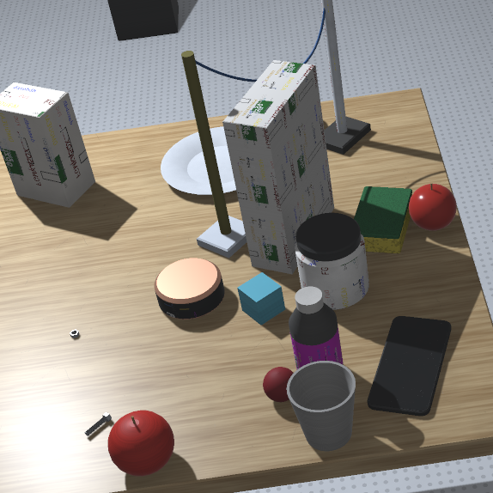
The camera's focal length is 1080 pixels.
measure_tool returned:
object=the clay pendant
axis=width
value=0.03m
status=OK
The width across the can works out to 0.08m.
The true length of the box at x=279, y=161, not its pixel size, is 0.26m.
